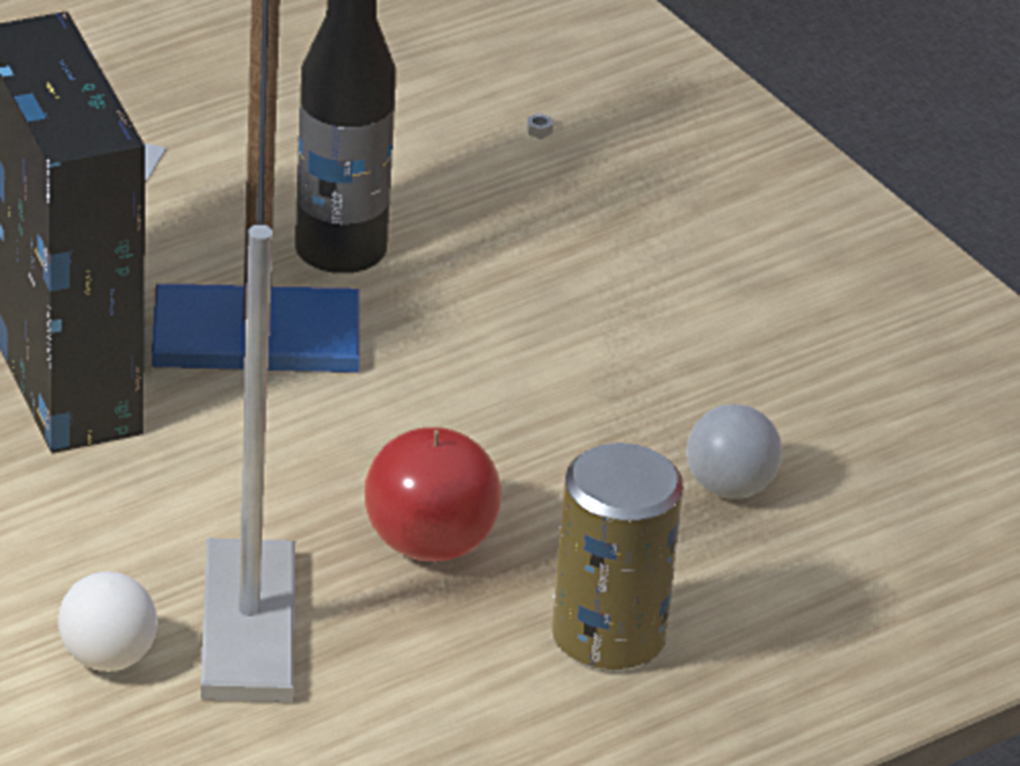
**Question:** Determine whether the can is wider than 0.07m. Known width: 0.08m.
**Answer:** Yes.

